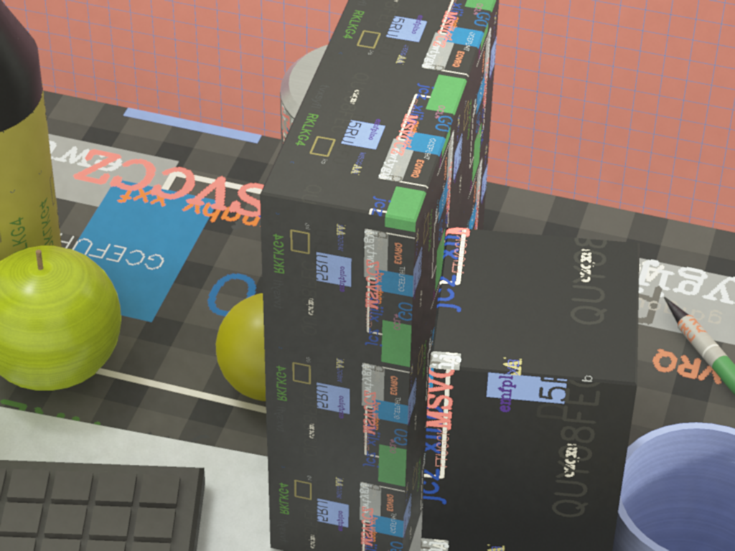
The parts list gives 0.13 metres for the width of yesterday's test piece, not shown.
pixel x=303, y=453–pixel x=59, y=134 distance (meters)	0.33
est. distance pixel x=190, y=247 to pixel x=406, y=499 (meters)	0.23
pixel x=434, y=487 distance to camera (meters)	0.72
